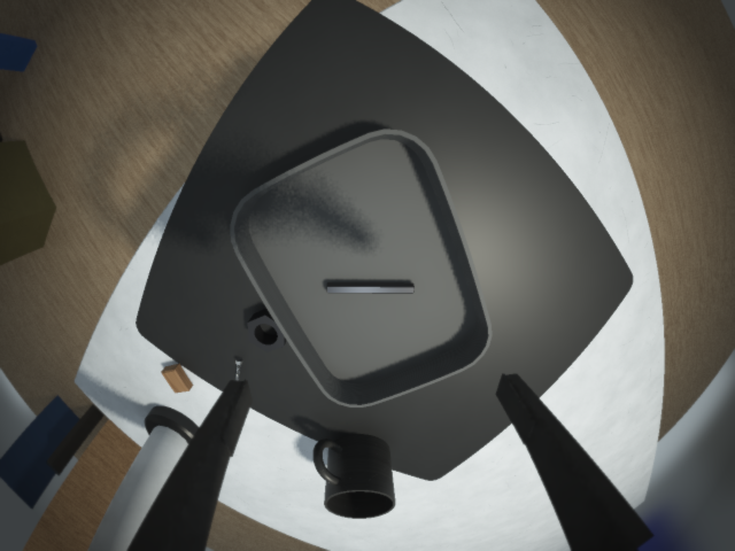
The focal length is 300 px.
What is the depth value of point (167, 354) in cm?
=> Close to 26.3 cm.
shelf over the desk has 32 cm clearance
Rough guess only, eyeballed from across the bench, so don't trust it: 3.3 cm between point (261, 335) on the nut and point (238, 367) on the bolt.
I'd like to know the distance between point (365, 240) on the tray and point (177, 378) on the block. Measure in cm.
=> I get 24.3 cm.
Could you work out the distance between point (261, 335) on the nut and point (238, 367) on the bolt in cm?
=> Estimated: 5.1 cm.
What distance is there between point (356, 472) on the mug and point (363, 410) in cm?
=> About 6.7 cm, straight-line.
